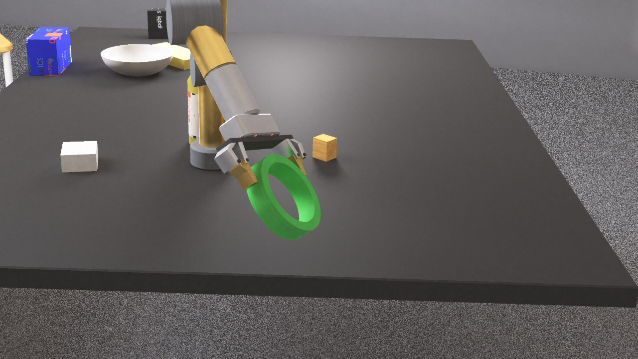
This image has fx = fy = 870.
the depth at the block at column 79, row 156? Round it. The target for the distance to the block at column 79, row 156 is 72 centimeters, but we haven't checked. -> 133 centimeters
